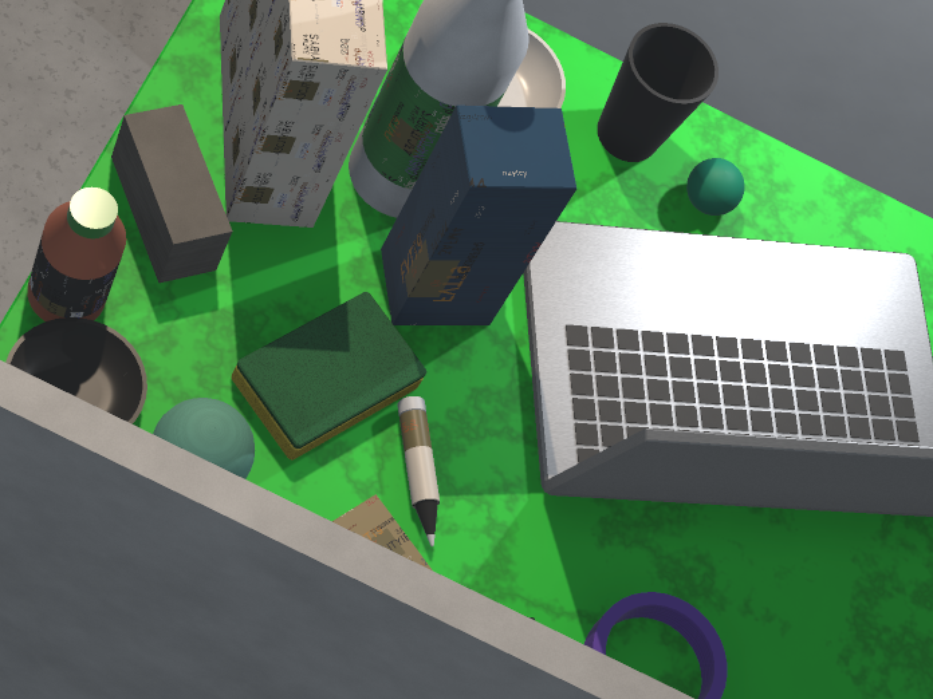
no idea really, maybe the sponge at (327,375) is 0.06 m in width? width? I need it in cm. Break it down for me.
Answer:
Depth ≈ 161.3 cm
Edges: (301, 326), (357, 423)
Size in pixels = √((357 − 301)² + (423 − 326)²) = 112 px
Focal length ≈ 2420 px
Actual size = depth × size in pixels / focal length = 161.3 × 112 / 2420 = 7.5 cm
